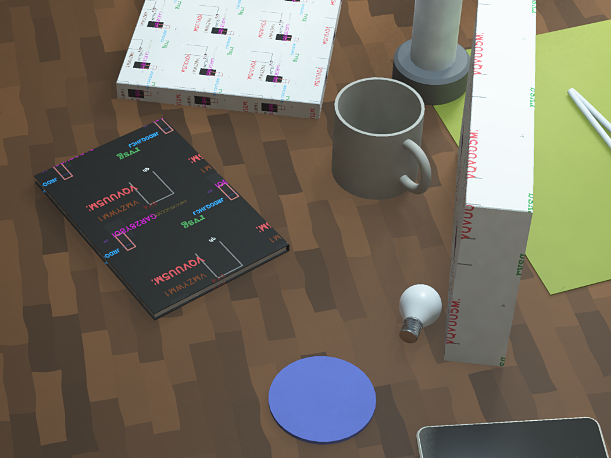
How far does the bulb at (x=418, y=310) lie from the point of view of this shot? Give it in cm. Roughly 128 cm.
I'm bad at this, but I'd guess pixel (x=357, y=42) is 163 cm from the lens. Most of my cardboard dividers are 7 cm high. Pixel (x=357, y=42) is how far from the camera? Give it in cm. Roughly 159 cm.
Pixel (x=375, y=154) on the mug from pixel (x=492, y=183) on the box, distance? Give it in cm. Roughly 24 cm.
